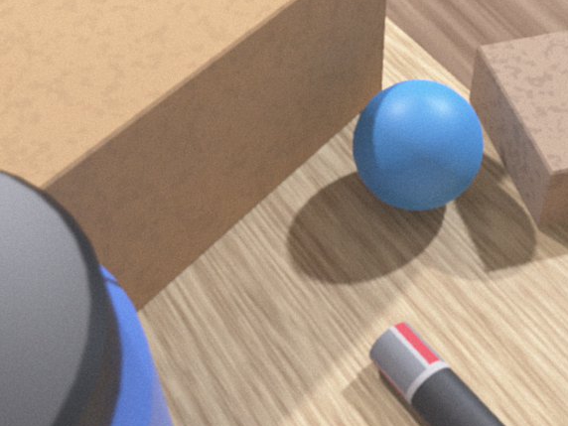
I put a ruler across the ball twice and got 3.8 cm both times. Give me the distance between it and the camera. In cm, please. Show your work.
Real span: about 3.8 cm (given)
Opposite edges: (353, 144), (483, 144)
Span in the image = 483 - 353 = 130 px
Focal length: about 900 px
Distance from the camera = focal length * real span / span in the image = 900 * 3.8 / 130 = 26.3 cm
